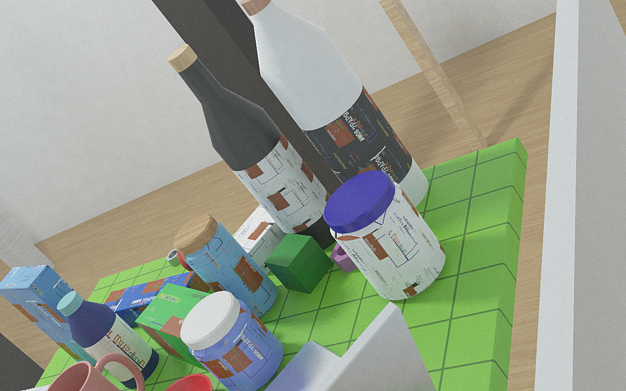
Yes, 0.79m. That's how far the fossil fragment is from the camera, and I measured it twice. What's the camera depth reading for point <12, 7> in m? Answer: ~3.631 metres.
